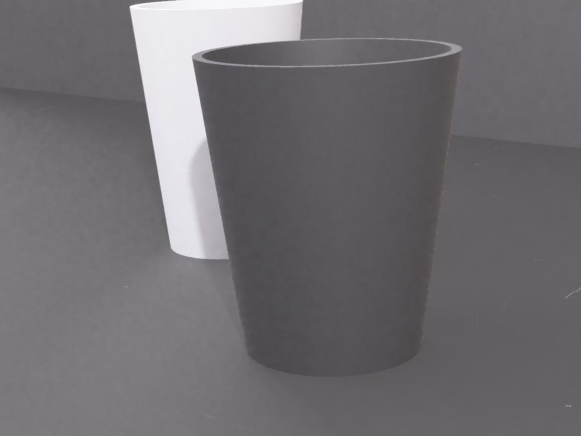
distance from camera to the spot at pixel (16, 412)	31.3 centimetres.
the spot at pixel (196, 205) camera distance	44.9 centimetres.
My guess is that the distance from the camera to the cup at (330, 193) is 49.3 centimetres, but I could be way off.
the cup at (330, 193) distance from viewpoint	30.9 centimetres.
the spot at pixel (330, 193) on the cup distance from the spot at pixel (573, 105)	38.4 centimetres.
